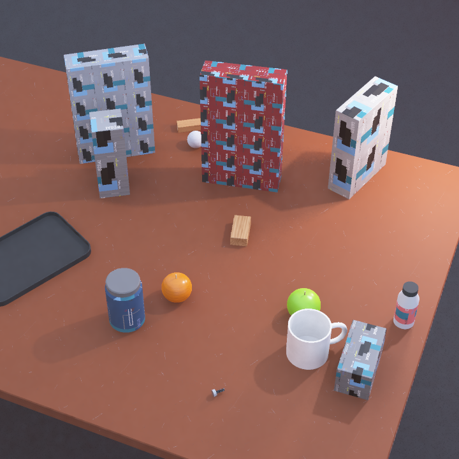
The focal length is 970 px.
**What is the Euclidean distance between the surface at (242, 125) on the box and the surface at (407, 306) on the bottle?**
0.54 m

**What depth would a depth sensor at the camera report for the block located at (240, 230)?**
2.15 m

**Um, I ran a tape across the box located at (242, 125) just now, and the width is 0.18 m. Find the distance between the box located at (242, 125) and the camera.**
2.09 m

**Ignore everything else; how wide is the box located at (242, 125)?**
0.18 m

